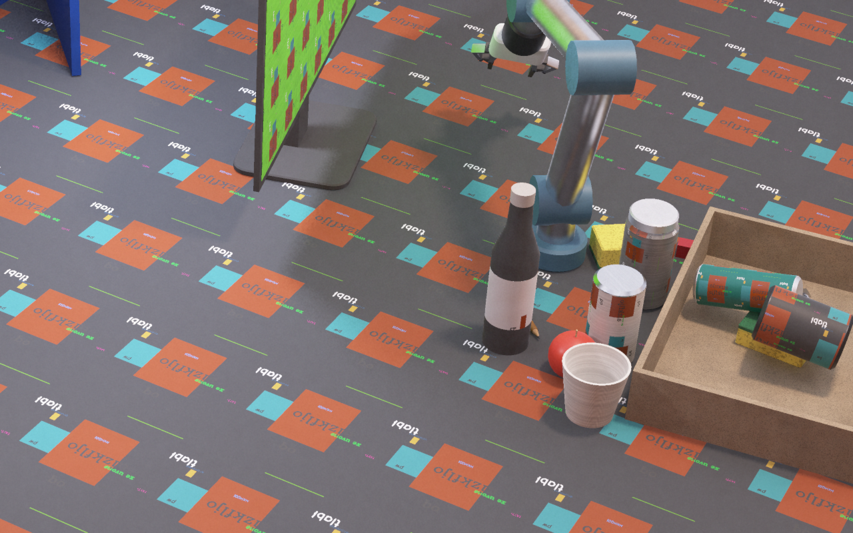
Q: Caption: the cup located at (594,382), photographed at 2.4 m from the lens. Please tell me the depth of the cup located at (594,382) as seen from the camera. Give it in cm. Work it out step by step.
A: Depth: about 240.0 cm (given)
No estimate is needed, so the answer is 240.0 cm.
